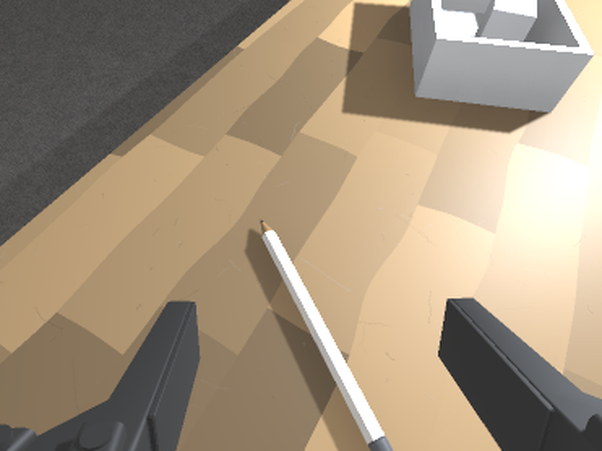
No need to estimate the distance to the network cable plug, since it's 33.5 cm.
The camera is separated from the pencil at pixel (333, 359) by 18.8 cm.
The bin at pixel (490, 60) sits 30.1 cm from the camera.
